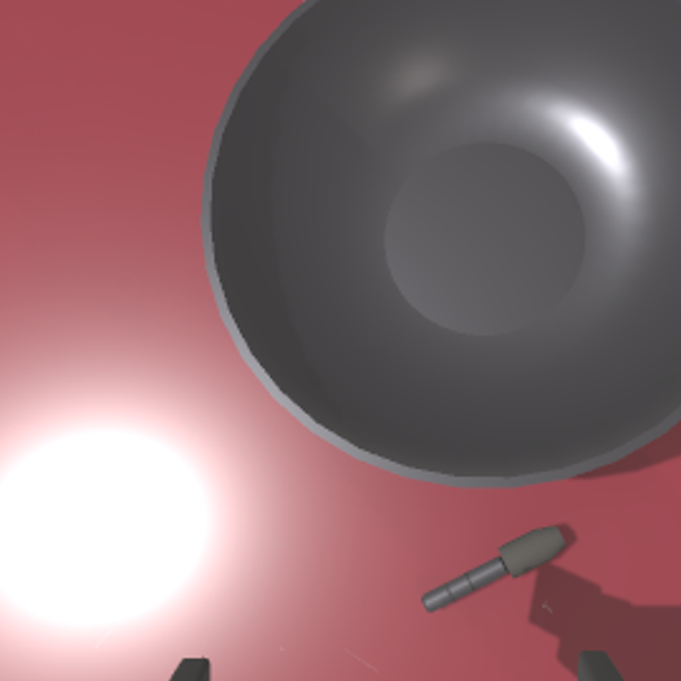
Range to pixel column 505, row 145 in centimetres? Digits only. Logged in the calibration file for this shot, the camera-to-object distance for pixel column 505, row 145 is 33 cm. 33
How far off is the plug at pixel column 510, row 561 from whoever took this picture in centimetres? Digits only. 29.4
